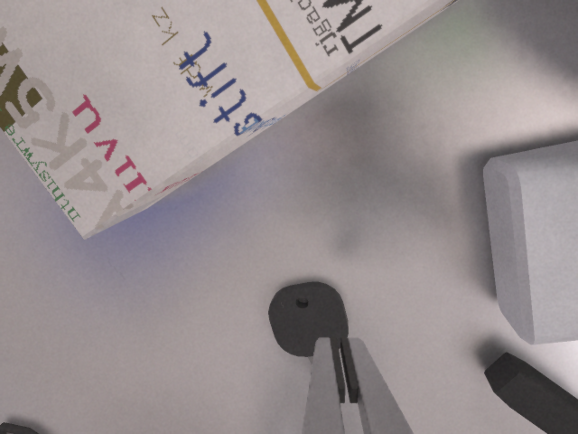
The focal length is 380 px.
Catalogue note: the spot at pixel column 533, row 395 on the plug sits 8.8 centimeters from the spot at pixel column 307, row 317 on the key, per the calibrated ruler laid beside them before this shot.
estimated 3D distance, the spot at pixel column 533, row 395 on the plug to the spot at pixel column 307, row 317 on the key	8.8 centimeters
